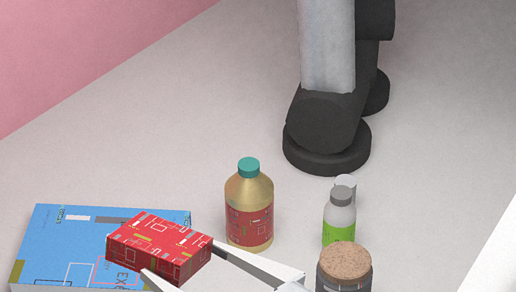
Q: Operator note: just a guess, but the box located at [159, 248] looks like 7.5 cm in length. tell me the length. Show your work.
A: Distance from the camera ≈ 99.7 cm
Edge pixels: (113, 231), (203, 265)
Size in the image = √((203 - 113)² + (265 - 231)²) = 96 px
Focal length ≈ 980 px
Physical size = distance from the camera × size in the image / focal length = 99.7 × 96 / 980 = 9.8 cm
